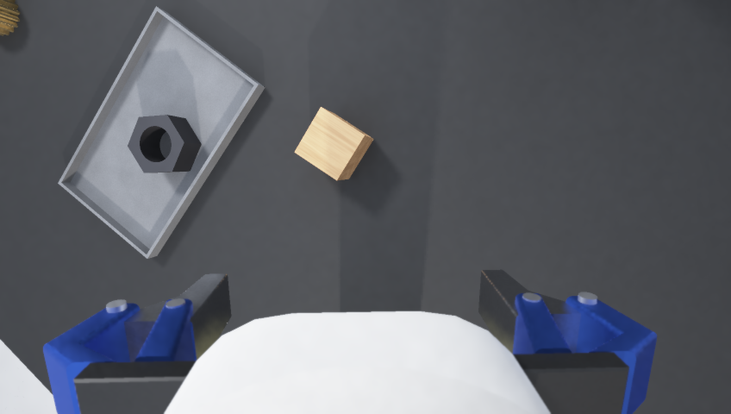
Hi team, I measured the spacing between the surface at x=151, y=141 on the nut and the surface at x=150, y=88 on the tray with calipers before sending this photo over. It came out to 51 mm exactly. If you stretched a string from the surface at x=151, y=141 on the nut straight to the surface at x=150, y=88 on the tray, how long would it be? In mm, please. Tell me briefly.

Straight line: 51 millimetres.

